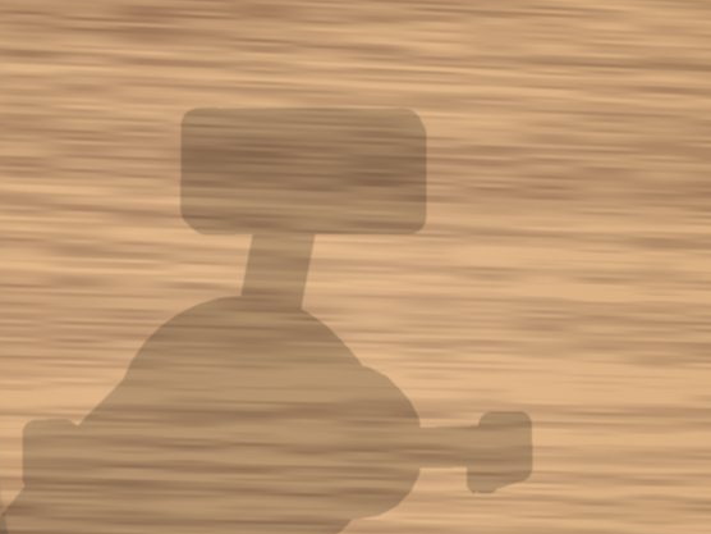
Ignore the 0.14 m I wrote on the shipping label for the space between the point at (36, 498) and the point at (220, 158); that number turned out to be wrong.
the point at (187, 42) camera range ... 0.23 m
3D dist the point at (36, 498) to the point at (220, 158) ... 0.1 m
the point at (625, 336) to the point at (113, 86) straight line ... 0.15 m
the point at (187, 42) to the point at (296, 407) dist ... 0.1 m
